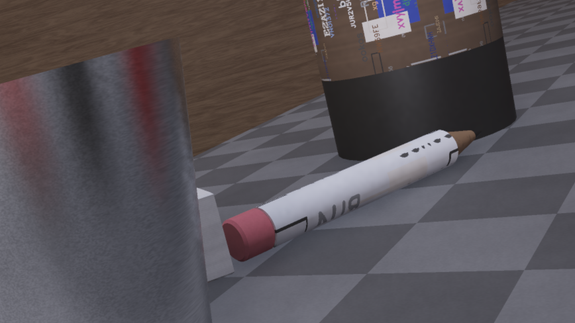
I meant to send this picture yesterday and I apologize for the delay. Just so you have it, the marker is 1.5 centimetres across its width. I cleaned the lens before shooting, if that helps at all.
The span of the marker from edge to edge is 1.5 centimetres.
